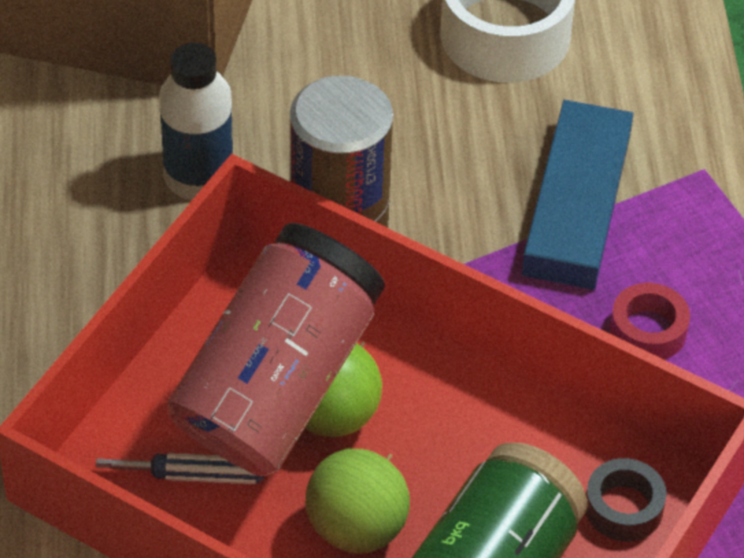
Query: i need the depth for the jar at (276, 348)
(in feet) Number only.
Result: 5.1
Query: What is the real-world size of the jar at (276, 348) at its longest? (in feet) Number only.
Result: 0.5
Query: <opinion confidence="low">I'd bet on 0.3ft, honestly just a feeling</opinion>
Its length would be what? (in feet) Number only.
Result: 0.5
